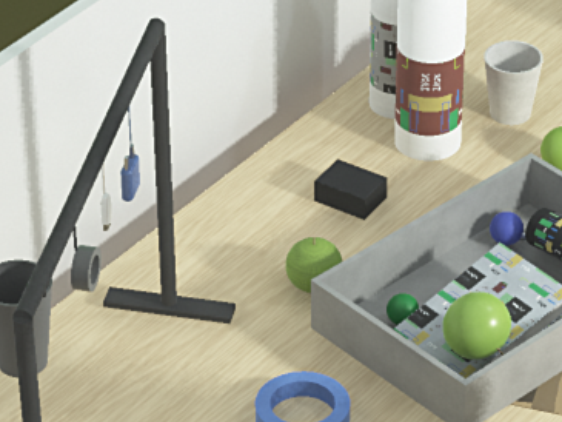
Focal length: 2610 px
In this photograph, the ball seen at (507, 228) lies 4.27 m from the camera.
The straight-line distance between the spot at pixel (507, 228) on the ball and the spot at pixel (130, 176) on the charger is 0.77 m.
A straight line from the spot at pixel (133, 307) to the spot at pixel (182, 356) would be 0.14 m long.
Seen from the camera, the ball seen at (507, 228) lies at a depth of 4.27 m.
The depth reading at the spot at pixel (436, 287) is 4.22 m.
